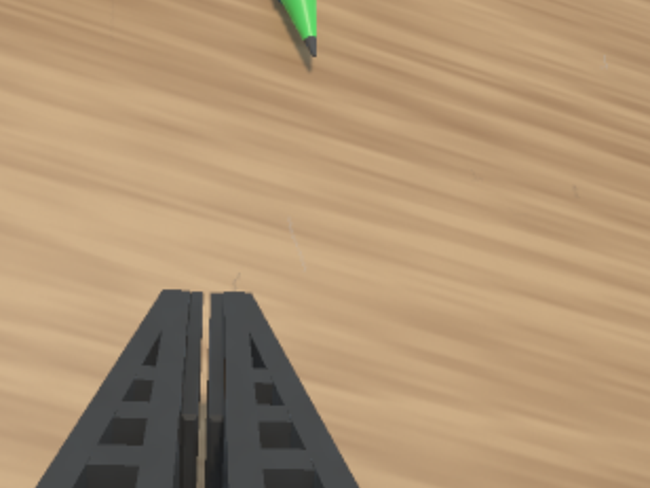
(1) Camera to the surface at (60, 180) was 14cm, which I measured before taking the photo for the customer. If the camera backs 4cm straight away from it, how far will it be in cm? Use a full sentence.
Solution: That comes to 18cm.
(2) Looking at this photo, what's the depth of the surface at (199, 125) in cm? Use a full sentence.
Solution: The surface at (199, 125) is at a depth of 15.3cm.
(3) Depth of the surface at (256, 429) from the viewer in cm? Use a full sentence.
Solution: The surface at (256, 429) has a depth from the camera of 7.3cm.
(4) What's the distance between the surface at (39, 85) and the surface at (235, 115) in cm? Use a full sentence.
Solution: Between the surface at (39, 85) and the surface at (235, 115), the distance is 3.6cm.
